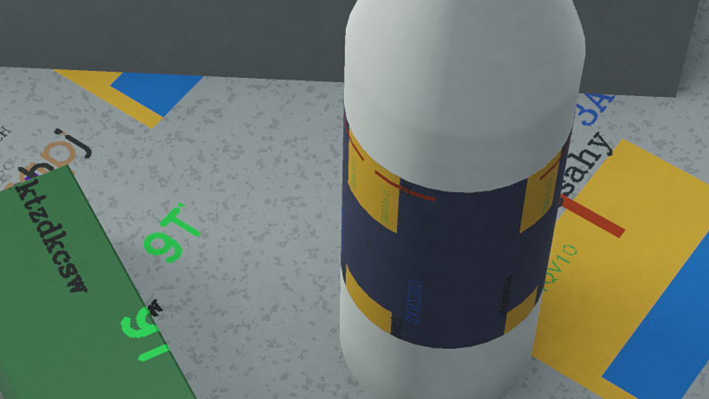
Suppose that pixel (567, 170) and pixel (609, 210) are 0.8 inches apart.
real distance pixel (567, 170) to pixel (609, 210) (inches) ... 0.8
